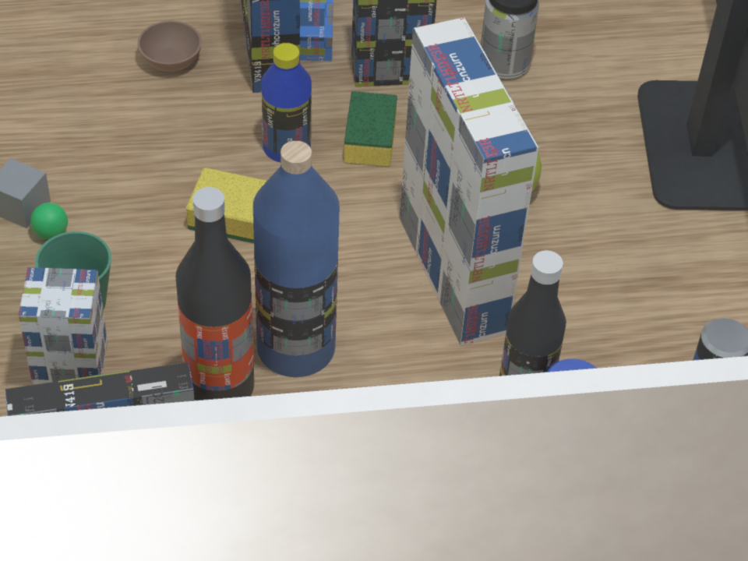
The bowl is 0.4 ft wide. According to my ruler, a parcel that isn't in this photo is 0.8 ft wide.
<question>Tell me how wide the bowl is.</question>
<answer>The span of the bowl from edge to edge is 0.4 ft.</answer>
